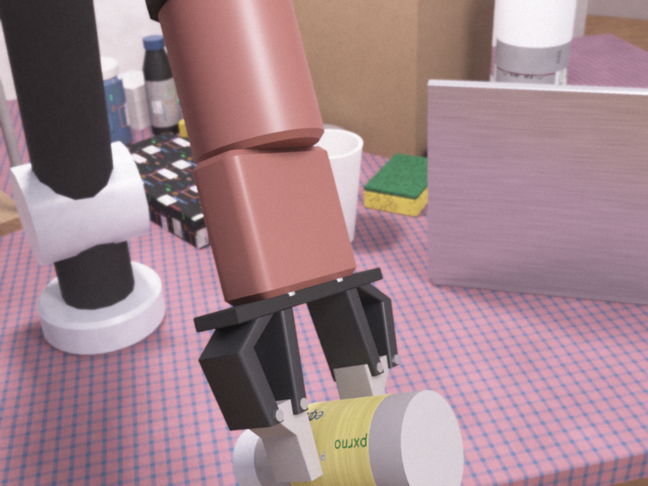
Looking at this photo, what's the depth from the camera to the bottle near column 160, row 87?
1098 mm
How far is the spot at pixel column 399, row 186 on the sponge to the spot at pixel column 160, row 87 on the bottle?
398 mm
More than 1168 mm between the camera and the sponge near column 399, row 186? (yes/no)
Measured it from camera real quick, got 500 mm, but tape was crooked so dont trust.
No
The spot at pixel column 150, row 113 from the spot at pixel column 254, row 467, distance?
857 mm
